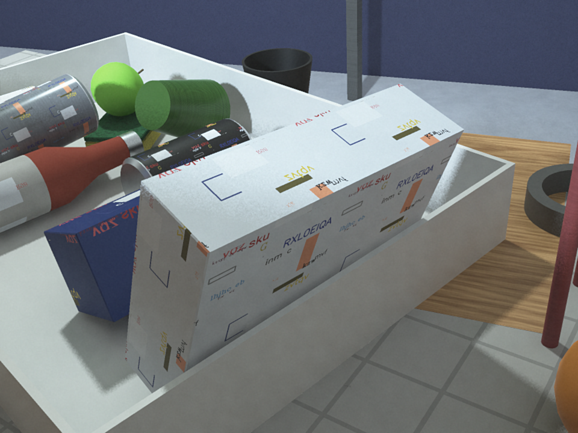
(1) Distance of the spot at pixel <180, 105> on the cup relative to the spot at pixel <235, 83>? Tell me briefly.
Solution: Around 10.2 cm.
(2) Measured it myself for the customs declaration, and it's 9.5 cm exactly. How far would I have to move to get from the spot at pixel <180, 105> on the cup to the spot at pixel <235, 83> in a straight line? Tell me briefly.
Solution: 9.5 cm, as you mentioned.
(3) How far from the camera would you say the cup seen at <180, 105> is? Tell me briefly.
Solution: 66.5 cm.
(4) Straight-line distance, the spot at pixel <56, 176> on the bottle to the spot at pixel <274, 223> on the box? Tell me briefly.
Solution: It comes to 34.9 cm.
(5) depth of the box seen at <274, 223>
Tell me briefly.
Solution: It's 32.2 cm away.
